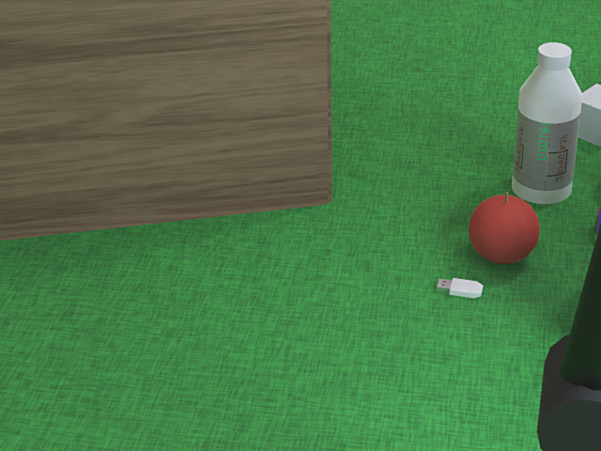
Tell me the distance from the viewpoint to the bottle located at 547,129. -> Around 1245 millimeters.
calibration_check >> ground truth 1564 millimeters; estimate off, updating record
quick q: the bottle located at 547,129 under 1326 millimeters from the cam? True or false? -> False.
